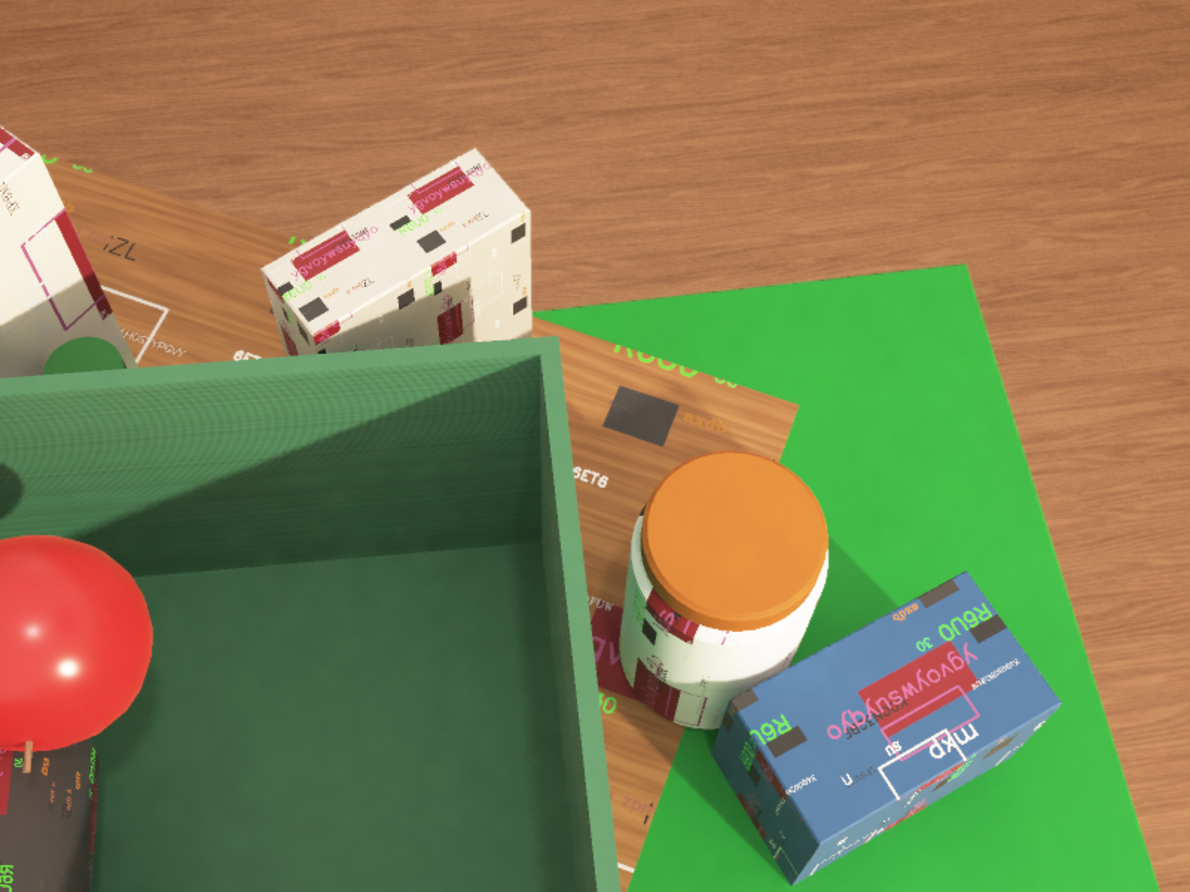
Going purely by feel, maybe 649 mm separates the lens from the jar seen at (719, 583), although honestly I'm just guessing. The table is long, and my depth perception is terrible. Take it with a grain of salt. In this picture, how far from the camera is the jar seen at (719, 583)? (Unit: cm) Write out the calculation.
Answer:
True span ≈ 7.0 cm
Endpoints: (631, 554), (807, 624)
Span in pixels = √((807 - 631)² + (624 - 554)²) = 189 px
Focal length ≈ 1550 px
Distance = focal length × true span / span in pixels = 1550 × 7.0 / 189 = 57.4 cm
